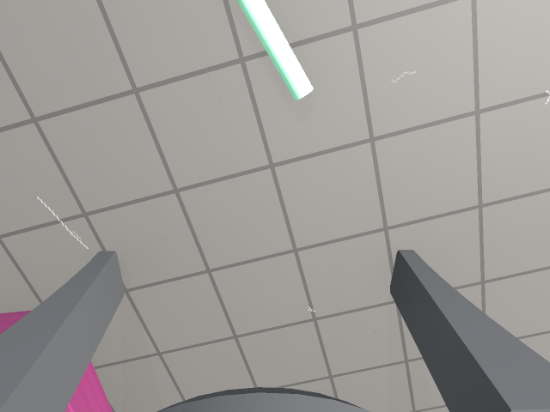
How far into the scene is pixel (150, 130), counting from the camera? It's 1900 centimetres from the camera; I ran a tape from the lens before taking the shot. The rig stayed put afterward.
That 1900 centimetres doesn't fit this picture. I'd estimate 10.3 centimetres.
